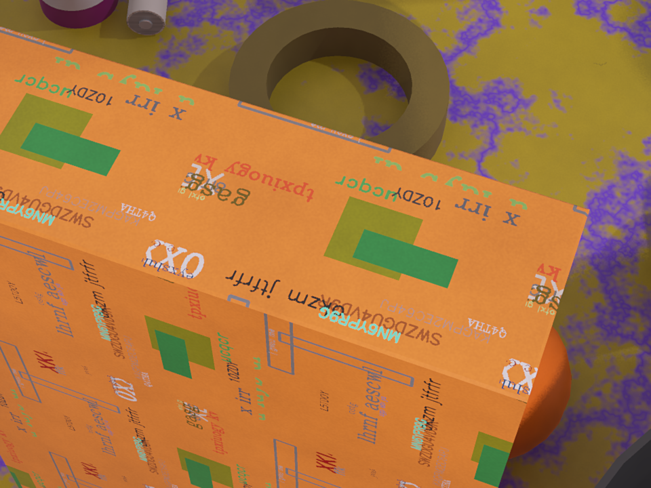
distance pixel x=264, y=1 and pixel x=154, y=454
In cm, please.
35.7 centimetres

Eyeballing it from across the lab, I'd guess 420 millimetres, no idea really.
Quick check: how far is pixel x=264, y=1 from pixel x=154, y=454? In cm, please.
35.7 centimetres

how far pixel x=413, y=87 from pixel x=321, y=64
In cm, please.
6.4 centimetres

